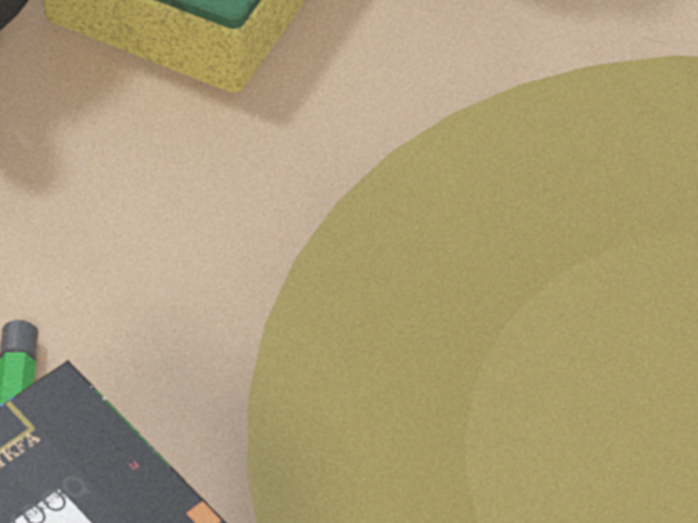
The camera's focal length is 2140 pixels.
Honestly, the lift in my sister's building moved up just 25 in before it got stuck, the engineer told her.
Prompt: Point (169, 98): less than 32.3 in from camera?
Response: Yes

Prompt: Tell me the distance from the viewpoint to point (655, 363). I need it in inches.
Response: Approx. 22.6 in

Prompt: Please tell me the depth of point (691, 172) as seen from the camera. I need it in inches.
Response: Approx. 24 in

